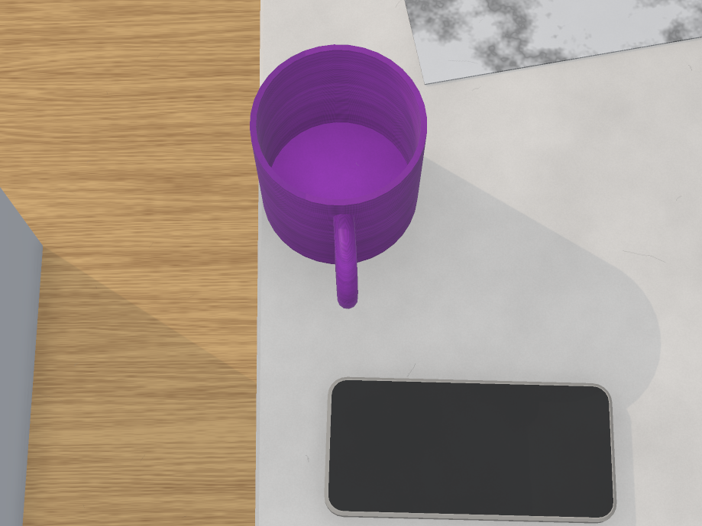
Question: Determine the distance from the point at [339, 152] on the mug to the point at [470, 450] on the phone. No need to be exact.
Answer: around 17 cm

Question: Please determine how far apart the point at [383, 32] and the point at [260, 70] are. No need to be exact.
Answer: around 7 cm

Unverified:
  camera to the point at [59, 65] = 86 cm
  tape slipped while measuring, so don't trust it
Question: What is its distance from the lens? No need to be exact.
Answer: around 168 cm

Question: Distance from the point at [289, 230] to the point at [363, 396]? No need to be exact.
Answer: around 9 cm

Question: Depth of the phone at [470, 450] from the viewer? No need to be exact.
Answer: around 58 cm

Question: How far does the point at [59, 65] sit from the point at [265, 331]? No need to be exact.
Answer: around 118 cm

